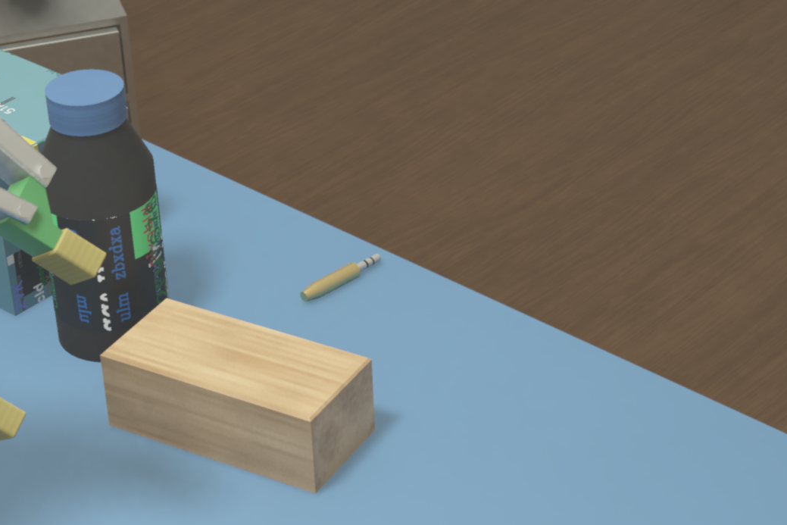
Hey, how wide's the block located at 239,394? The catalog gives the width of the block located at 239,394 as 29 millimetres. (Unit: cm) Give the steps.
True size: about 2.9 cm (given)
No estimate is needed, so the answer is 2.9 cm.
